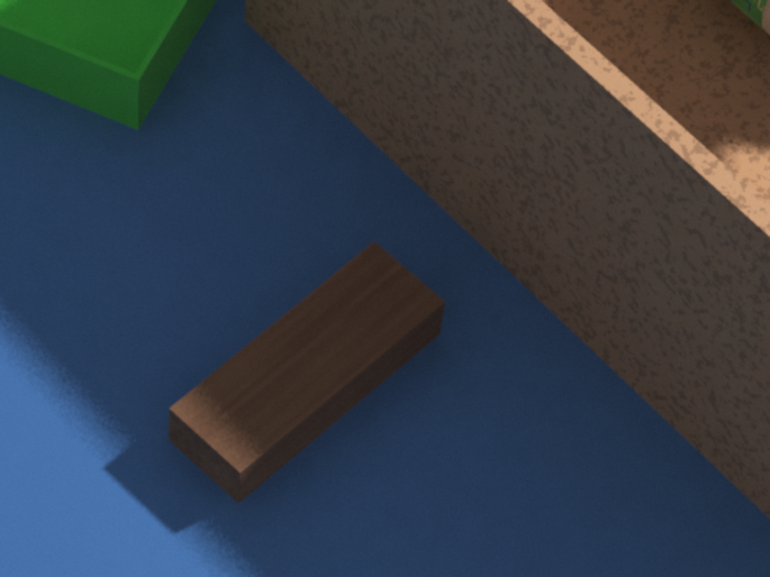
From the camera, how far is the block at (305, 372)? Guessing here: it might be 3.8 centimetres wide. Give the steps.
Actual span ≈ 3.5 cm
Endpoints: (270, 326), (343, 414)
Span in the image = √((343 − 270)² + (414 − 326)²) = 114 px
Focal length ≈ 3150 px
Depth = focal length × actual span ÷ span in the image = 3150 × 3.5 ÷ 114 = 96.7 cm
